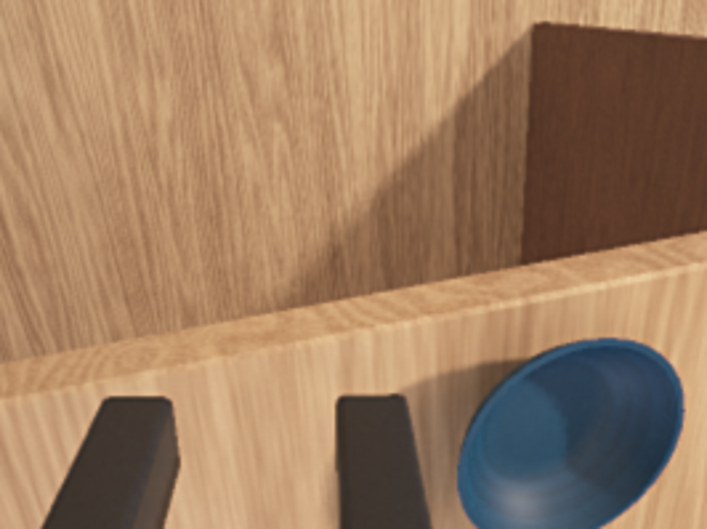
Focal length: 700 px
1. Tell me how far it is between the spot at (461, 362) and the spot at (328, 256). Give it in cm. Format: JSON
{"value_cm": 85.4}
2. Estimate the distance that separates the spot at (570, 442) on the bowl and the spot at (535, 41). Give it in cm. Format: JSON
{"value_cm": 90}
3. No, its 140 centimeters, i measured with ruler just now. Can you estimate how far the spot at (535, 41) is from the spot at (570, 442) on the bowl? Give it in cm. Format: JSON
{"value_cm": 140}
